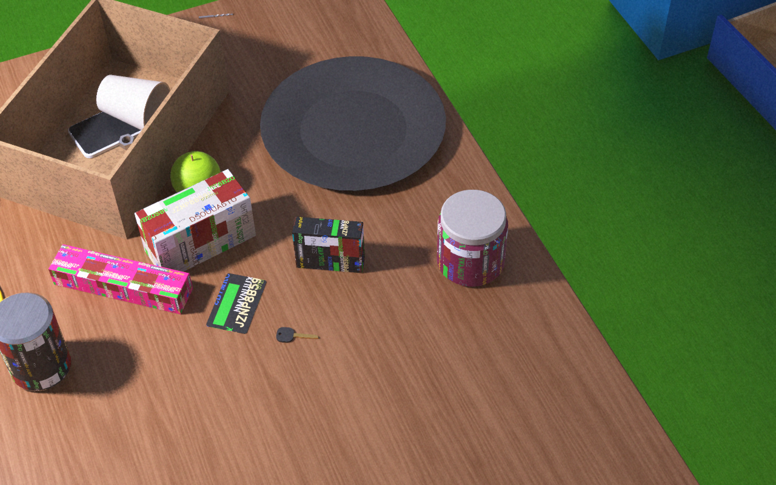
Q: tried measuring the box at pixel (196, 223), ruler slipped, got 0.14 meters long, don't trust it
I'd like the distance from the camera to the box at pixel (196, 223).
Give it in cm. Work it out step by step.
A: Physical size ~ 15.1 cm
Edge pixels: (144, 248), (250, 199)
Size in pixels = sqrt((250 - 144)**2 + (248 - 199)**2) = 117 px
Focal length ~ 1250 px
Depth = focal length * physical size / size in pixels = 1250 * 15.1 / 117 = 161.3 cm
